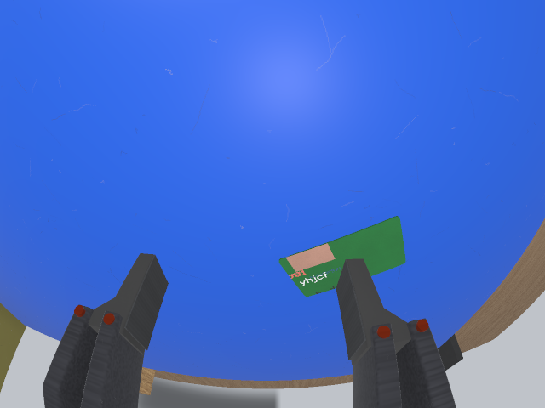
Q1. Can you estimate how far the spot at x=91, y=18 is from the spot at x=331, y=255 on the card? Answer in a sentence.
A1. The Euclidean distance from the spot at x=331, y=255 on the card to the spot at x=91, y=18 measures 200 millimeters.

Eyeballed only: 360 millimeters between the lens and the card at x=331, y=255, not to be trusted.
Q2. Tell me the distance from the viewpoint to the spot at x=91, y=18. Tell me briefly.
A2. The spot at x=91, y=18 sits 72 millimeters from the camera.

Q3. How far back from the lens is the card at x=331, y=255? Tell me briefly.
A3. The card at x=331, y=255 sits 162 millimeters from the camera.

